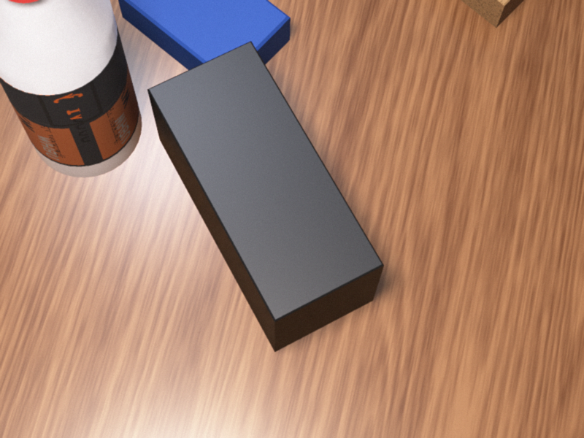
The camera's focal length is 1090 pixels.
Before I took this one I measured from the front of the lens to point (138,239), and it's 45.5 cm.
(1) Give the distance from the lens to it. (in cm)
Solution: 45.5 cm
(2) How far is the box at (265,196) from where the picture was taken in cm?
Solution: 40.9 cm
